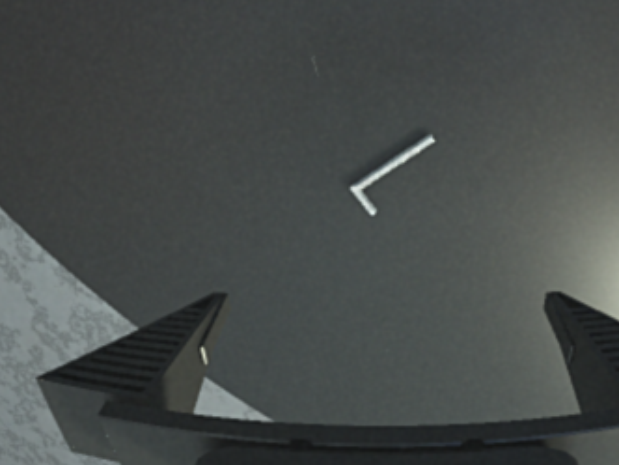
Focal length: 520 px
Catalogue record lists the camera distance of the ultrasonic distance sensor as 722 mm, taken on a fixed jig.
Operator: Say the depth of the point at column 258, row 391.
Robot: 310 mm.
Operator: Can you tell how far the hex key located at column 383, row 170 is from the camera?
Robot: 228 mm.
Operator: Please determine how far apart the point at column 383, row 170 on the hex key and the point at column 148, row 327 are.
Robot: 128 mm.
